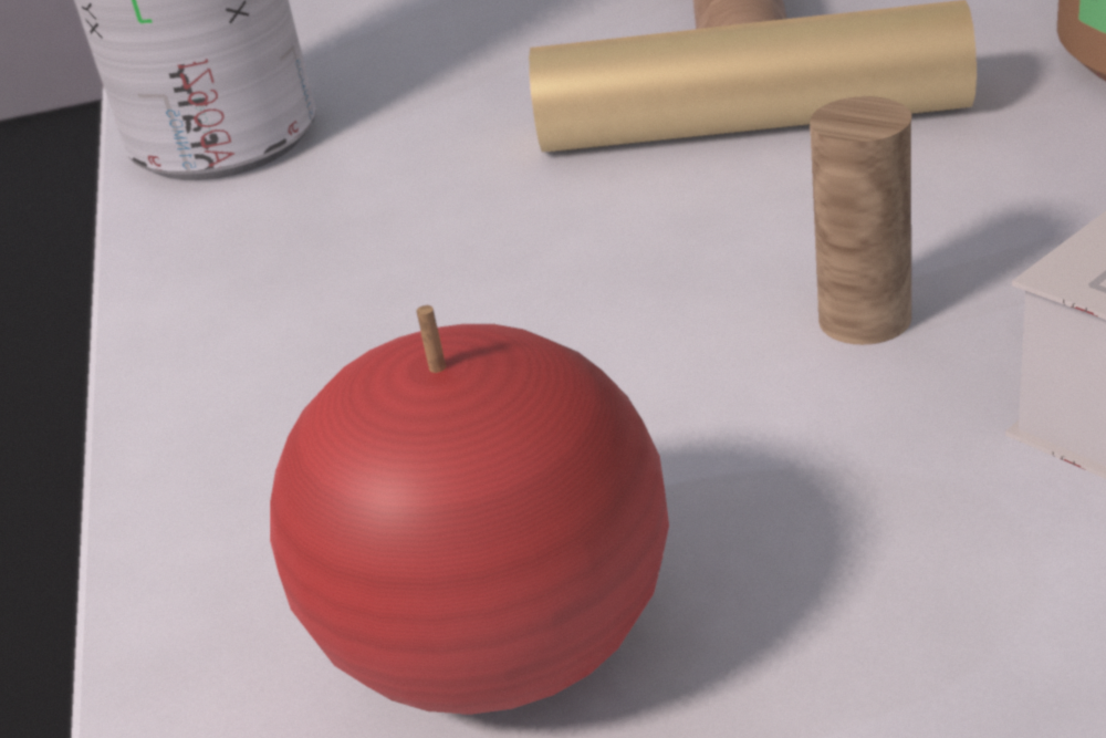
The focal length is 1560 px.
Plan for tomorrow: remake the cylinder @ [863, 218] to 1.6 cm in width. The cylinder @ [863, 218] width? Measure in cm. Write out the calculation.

Distance from the camera: about 31.0 cm
Edge pixels: (814, 220), (910, 220)
Span in the image = 910 - 814 = 96 px
Real span = distance from the camera * span in the image / focal length = 31.0 * 96 / 1560 = 1.9 cm
